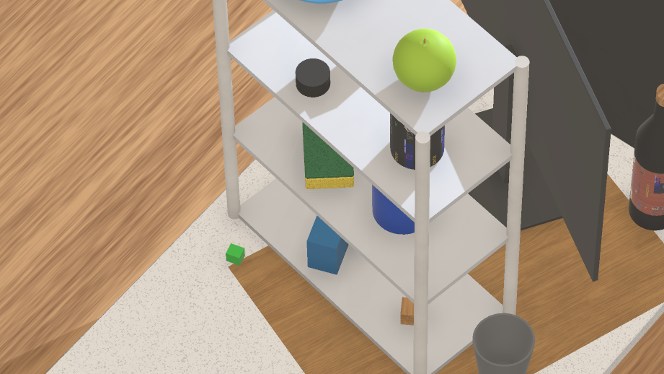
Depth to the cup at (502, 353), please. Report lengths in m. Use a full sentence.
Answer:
Measured from the camera, the cup at (502, 353) is 5.04 m away.
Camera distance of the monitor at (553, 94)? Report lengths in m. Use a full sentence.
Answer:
The camera is separated from the monitor at (553, 94) by 4.89 m.
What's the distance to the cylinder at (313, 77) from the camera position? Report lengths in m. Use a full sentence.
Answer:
In camera coordinates, the cylinder at (313, 77) has a depth of 4.8 m.
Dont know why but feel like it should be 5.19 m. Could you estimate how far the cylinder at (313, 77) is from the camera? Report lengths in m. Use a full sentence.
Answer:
The camera sees the cylinder at (313, 77) at a depth of 4.8 m.
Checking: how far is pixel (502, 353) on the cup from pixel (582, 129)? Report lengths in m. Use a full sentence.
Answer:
From pixel (502, 353) on the cup to pixel (582, 129) it is 0.42 m.
